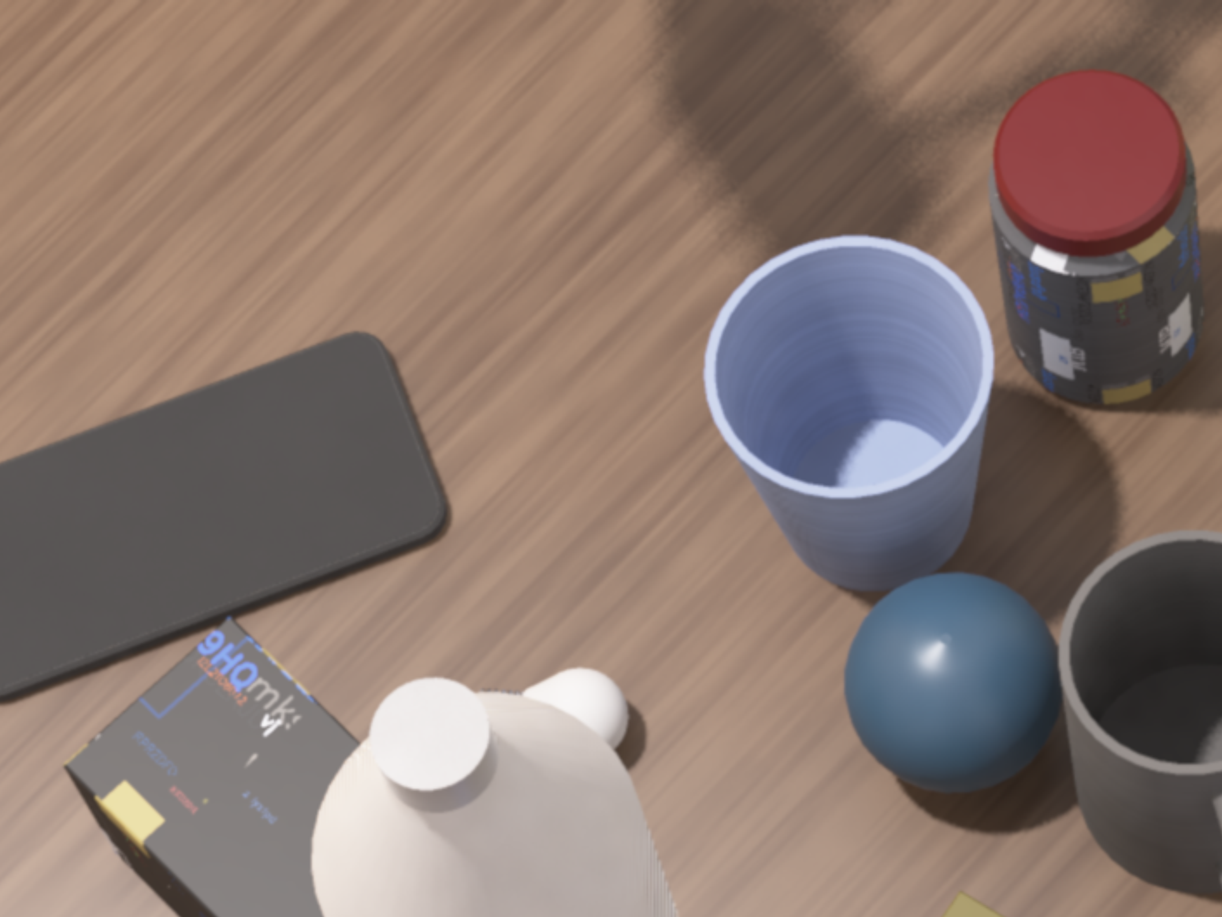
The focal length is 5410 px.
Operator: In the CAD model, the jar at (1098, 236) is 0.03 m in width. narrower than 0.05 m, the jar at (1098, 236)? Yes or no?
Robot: Yes.
